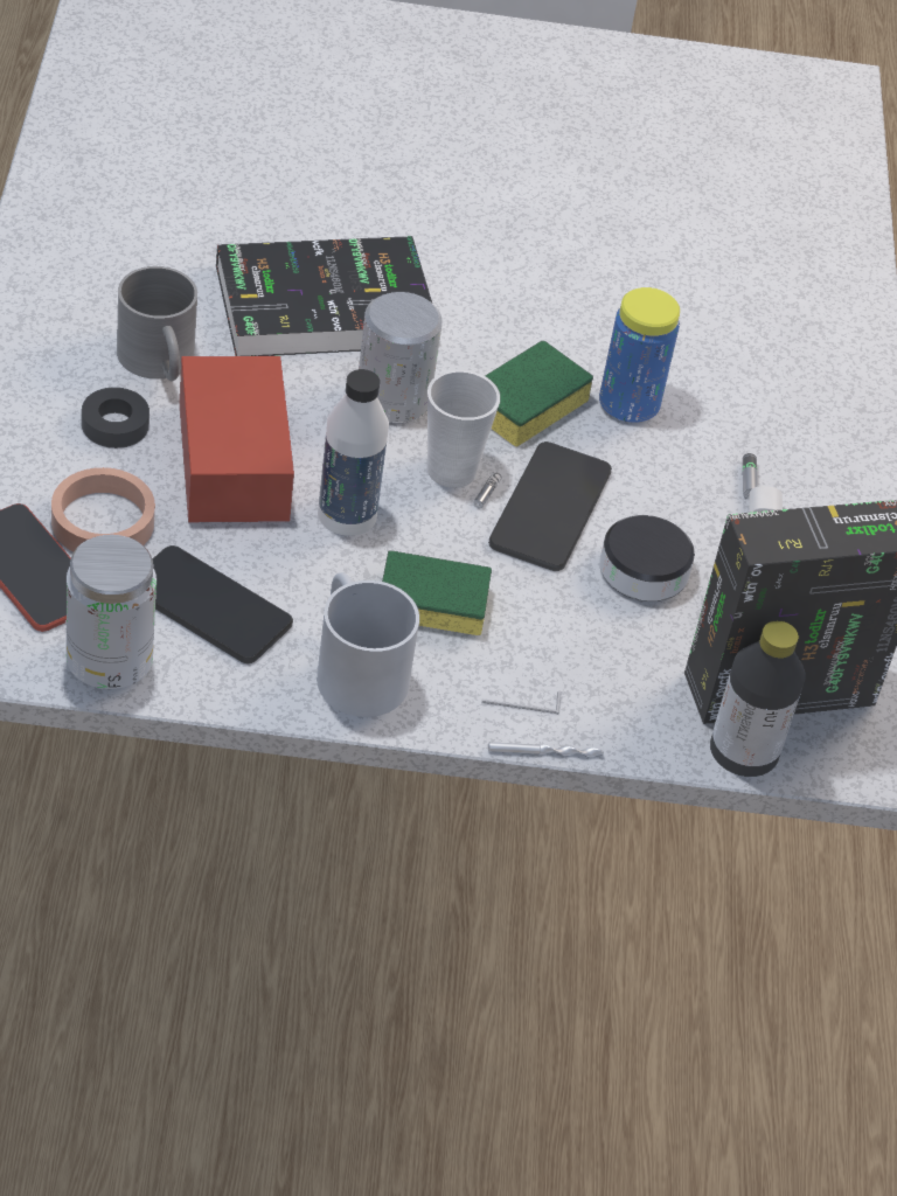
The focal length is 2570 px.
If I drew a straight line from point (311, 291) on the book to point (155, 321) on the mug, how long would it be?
19 cm

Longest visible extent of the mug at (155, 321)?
11 cm

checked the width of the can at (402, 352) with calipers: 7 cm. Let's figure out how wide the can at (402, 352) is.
7 cm

